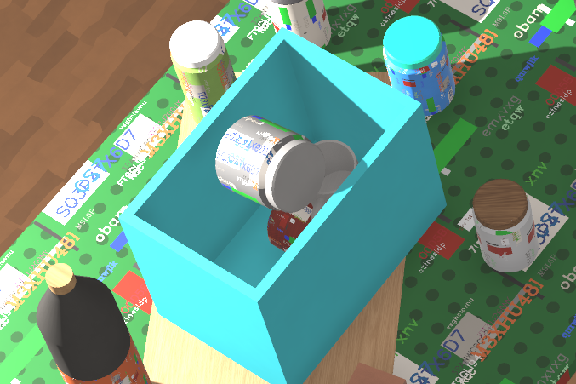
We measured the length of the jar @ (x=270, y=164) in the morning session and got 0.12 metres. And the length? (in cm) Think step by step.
True size = 12.0 cm (as stated)
No estimate is needed, so the answer is 12.0 cm.
